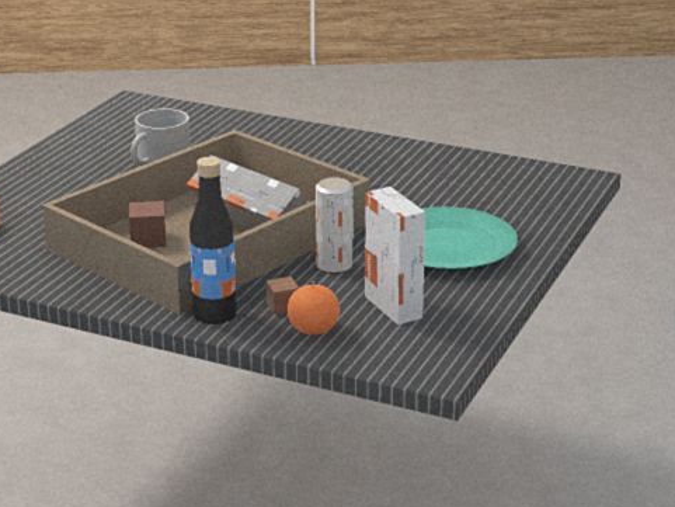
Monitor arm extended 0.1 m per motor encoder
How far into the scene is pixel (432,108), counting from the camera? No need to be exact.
4.5 m
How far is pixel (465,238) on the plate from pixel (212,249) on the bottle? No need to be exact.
0.5 m
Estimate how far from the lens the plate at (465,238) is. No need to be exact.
2.3 m
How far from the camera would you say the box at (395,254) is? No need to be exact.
2.1 m
